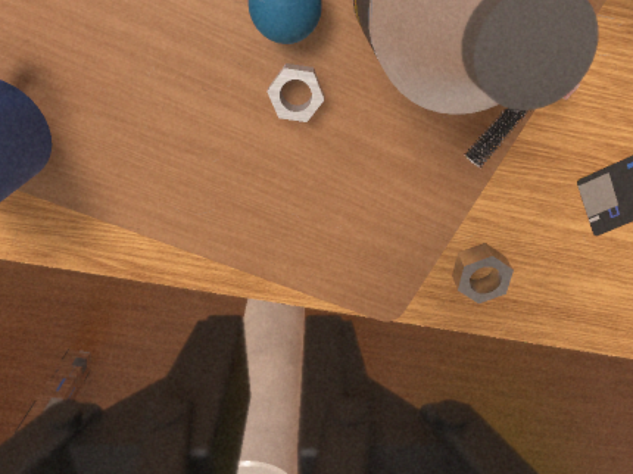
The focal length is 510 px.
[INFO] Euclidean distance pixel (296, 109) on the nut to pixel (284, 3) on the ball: 73 mm
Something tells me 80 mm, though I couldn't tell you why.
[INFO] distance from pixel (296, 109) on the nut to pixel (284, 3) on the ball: 73 mm
